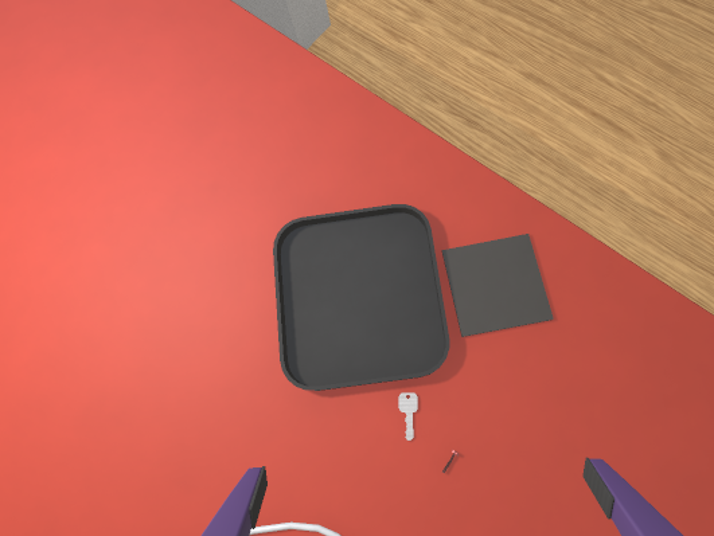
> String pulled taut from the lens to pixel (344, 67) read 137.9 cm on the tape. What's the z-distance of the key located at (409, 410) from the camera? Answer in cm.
43.3
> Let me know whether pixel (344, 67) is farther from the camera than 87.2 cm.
yes
